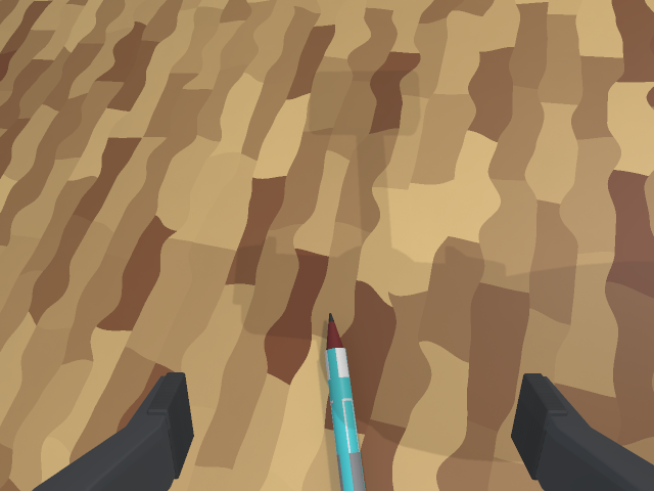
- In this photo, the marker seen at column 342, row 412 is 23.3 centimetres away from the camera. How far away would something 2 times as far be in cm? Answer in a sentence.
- That comes to 46.6 centimetres.
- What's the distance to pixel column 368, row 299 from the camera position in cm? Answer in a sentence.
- The camera is 26.9 centimetres from pixel column 368, row 299.
